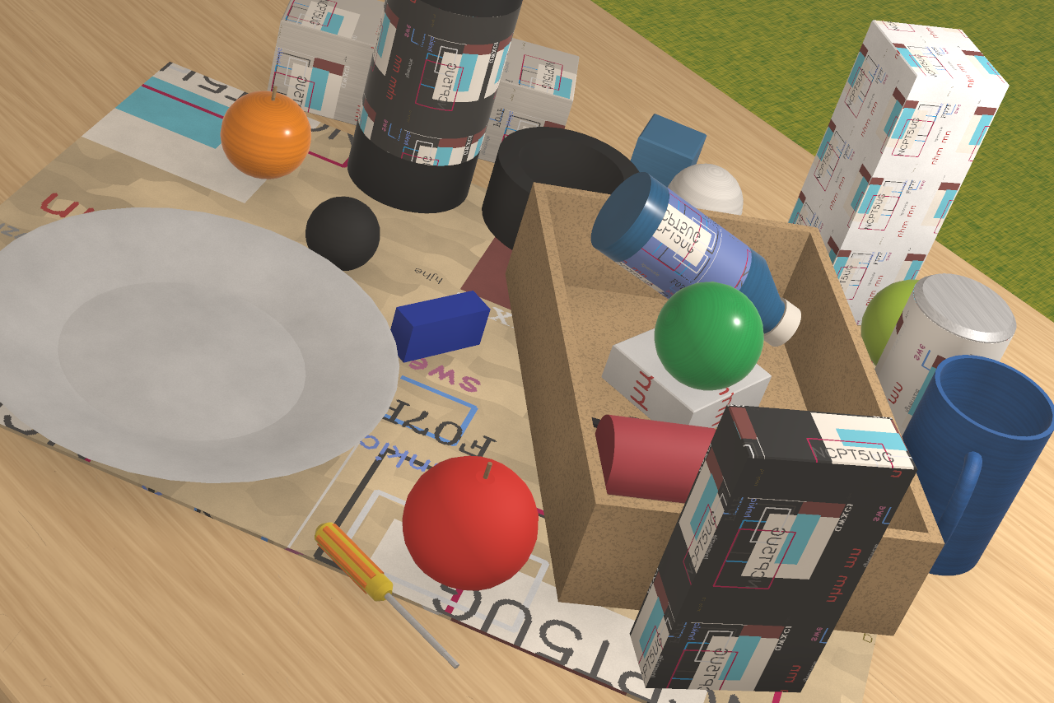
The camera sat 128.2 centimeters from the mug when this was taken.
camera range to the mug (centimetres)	128.2
